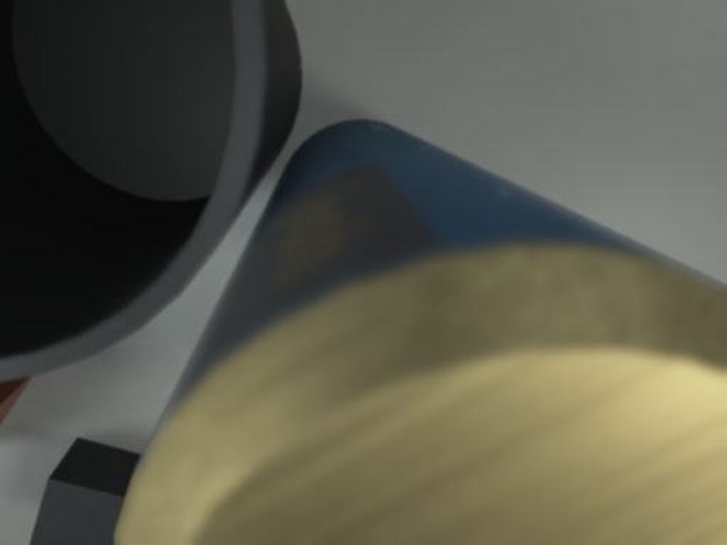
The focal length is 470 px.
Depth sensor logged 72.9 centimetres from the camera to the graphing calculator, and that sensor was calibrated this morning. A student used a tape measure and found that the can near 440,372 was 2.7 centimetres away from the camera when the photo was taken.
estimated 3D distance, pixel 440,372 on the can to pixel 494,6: 17.3 centimetres
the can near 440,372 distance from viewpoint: 2.7 centimetres
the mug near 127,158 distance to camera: 16.7 centimetres
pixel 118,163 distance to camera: 16.7 centimetres
